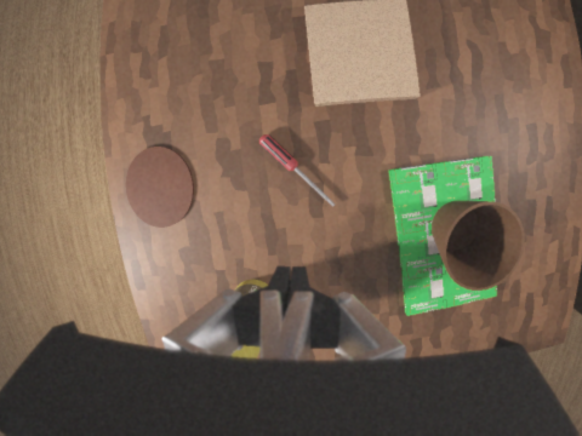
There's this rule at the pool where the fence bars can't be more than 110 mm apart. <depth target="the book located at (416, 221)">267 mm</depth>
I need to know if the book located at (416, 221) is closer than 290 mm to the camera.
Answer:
yes
